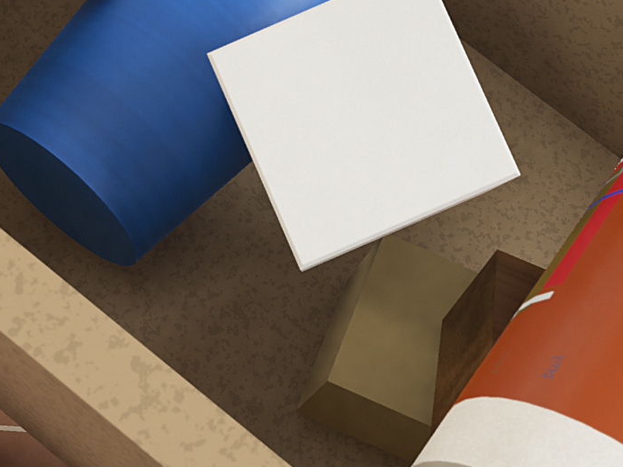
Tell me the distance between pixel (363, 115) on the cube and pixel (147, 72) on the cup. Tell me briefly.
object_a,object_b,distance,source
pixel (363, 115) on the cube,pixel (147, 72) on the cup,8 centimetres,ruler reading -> The distance from pixel (363, 115) on the cube to pixel (147, 72) on the cup is 8 centimetres.
